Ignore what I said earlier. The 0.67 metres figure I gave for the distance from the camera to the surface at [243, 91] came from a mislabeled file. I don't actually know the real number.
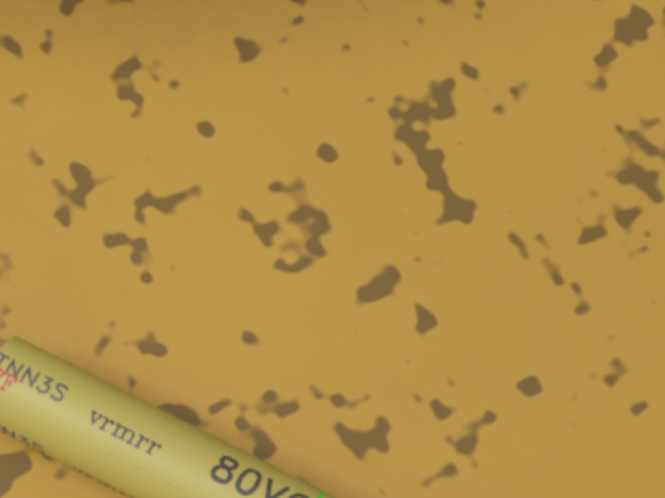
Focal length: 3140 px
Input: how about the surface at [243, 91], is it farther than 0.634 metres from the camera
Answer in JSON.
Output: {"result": false}
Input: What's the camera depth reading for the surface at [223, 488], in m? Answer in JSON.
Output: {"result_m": 0.462}
